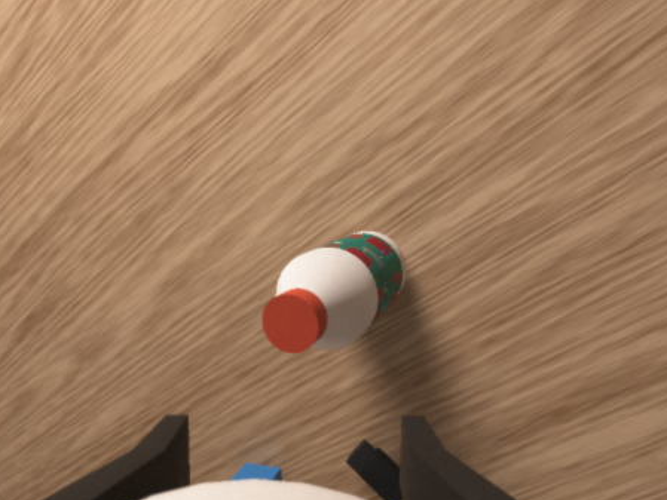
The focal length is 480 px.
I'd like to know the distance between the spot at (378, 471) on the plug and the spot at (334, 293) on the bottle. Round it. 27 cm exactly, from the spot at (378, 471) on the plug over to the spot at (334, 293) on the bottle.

Between the spot at (378, 471) on the plug and the spot at (334, 293) on the bottle, the distance is 27 cm.

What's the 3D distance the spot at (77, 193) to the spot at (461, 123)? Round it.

The Euclidean distance from the spot at (77, 193) to the spot at (461, 123) measures 48 cm.

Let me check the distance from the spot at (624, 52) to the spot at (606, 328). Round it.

The straight-line distance between the spot at (624, 52) and the spot at (606, 328) is 24 cm.

